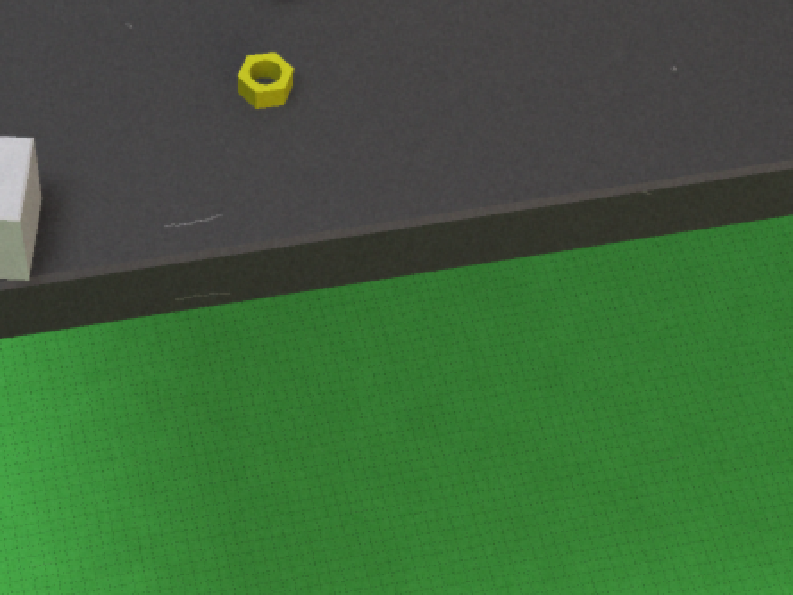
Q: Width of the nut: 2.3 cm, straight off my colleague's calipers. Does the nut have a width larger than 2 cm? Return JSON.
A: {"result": true}
